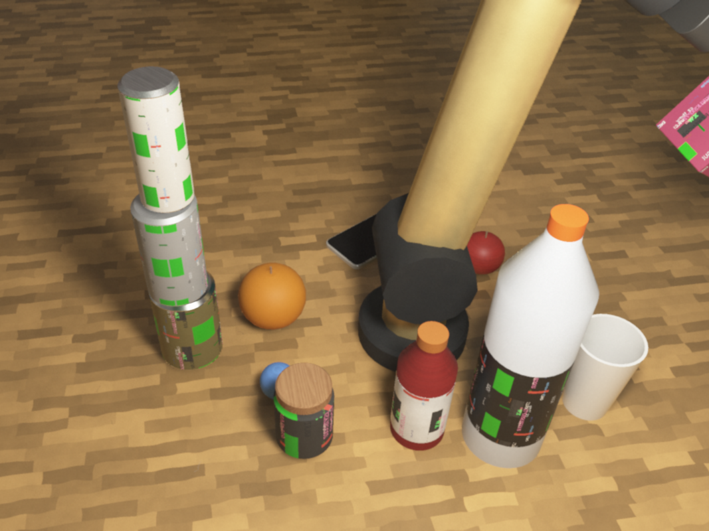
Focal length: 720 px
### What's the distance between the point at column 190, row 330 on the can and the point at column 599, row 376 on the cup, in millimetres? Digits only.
443

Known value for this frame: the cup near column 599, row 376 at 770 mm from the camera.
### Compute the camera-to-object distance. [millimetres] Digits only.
770

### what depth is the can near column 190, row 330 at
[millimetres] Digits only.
810

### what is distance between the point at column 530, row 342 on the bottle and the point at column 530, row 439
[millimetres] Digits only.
152

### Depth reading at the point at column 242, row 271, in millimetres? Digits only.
988

